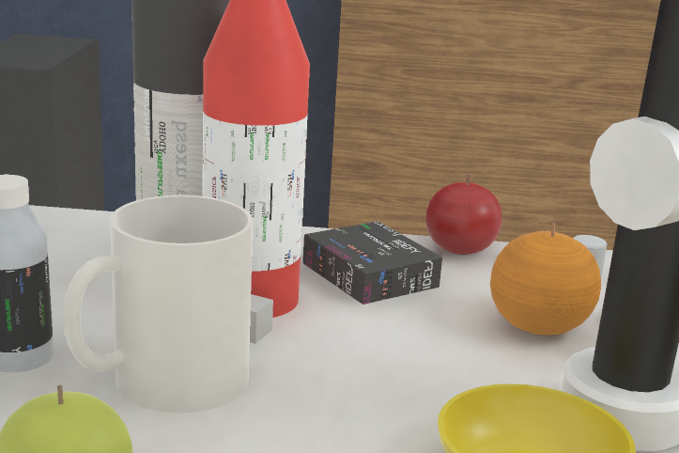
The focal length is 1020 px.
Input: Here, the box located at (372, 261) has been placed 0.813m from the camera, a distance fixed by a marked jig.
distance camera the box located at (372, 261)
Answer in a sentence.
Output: The camera is 0.813m from the box located at (372, 261).
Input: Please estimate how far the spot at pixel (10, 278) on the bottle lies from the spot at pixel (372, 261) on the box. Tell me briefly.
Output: 0.29m
